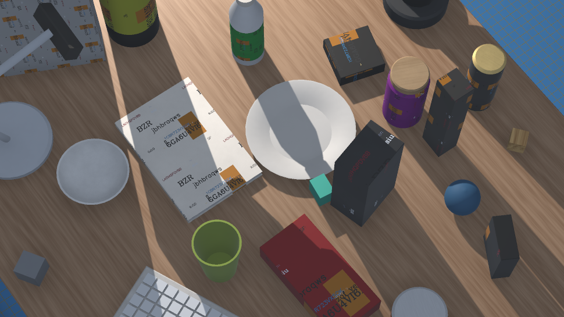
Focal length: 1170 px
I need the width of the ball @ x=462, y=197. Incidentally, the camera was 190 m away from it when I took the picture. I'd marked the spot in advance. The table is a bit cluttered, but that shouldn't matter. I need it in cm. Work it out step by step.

190 m can't be right, so I'll go by the picture.
Distance from the camera ≈ 181.0 cm
Endpoints: (449, 210), (475, 184)
Span in the image = √((475 - 449)² + (210 - 184)²) = 37 px
True span = distance from the camera · span in the image / focal length = 181.0 · 37 / 1170 = 5.7 cm
